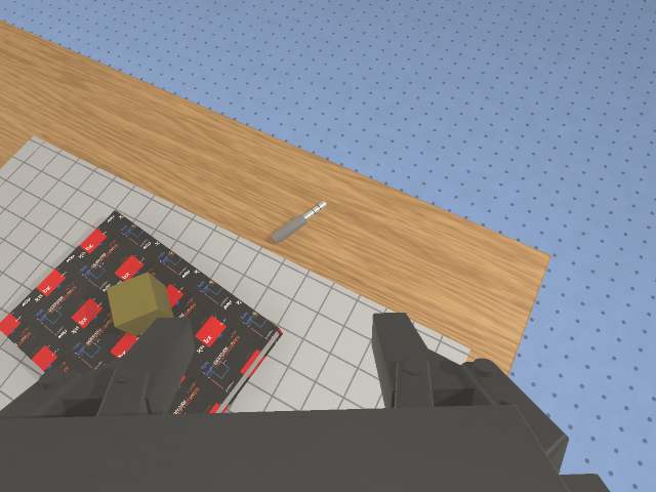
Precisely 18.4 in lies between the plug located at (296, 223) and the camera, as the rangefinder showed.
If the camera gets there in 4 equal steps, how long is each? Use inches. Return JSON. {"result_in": 4.6}
